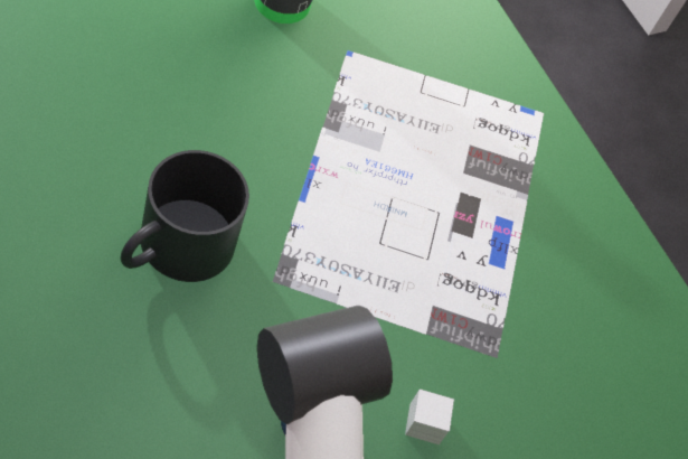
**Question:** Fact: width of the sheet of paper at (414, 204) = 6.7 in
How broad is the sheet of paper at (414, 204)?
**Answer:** 6.7 in

